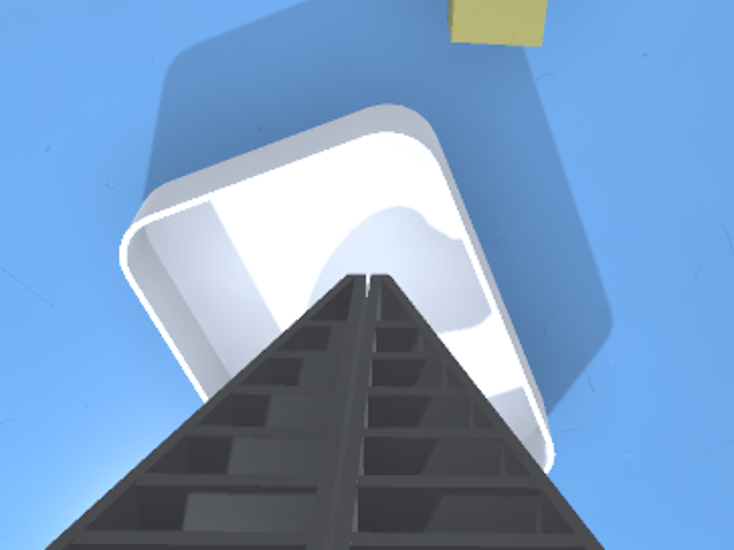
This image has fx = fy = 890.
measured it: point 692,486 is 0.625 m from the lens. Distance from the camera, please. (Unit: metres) The camera sees point 692,486 at a depth of 0.625 m.
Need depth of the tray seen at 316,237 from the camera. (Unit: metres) The camera sees the tray seen at 316,237 at a depth of 0.53 m.
